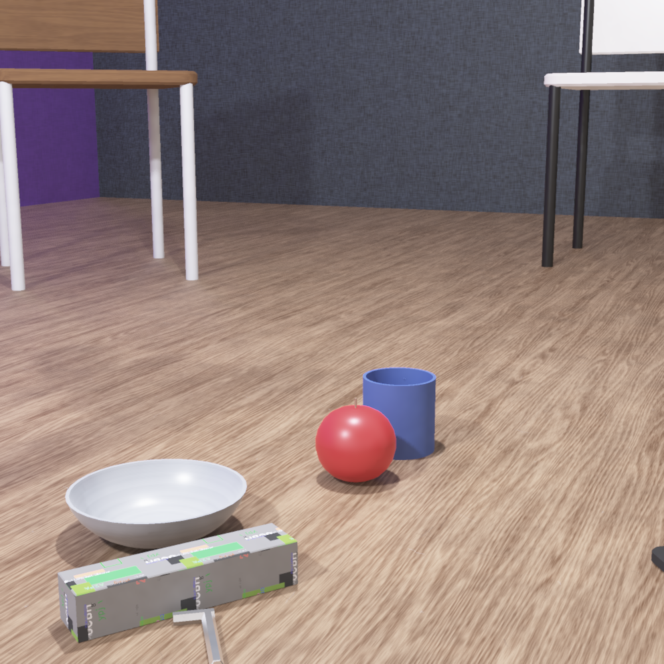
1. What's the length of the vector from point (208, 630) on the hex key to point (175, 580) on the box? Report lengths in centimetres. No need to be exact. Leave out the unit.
5
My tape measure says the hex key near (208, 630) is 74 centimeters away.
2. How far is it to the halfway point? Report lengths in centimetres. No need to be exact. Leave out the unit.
37
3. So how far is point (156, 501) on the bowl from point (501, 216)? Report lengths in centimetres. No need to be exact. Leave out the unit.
295
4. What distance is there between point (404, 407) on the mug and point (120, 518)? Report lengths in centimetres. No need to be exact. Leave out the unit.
33
